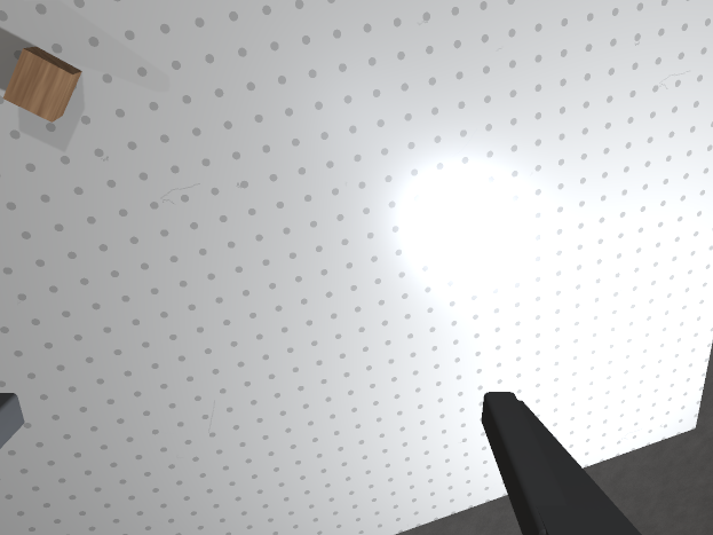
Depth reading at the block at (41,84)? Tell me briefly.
Along the camera's viewing axis, the block at (41,84) is 10.7 inches out.

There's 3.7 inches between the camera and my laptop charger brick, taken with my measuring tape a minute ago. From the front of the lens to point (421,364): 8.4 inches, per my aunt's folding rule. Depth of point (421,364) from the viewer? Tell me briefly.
The camera sees point (421,364) at a depth of 8.4 inches.

